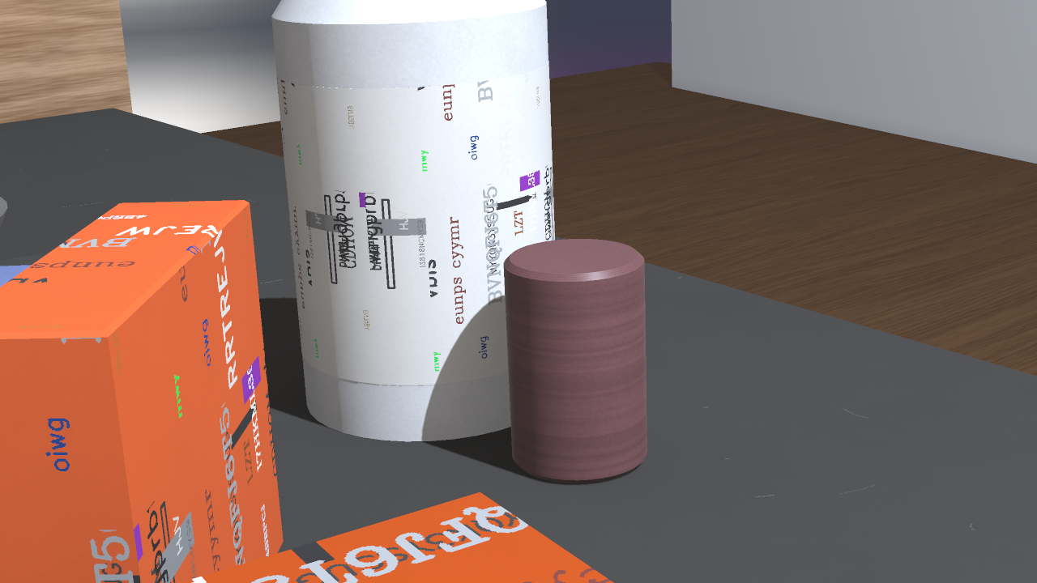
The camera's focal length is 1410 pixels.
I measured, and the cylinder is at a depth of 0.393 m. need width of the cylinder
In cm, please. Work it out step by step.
Depth = 39.3 cm (as stated)
Edge pixels: (508, 362), (645, 360)
Size in the image = √((645 - 508)² + (362 - 360)²) = 137 px
True size = depth × size in the image / focal length = 39.3 × 137 / 1410 = 3.8 cm
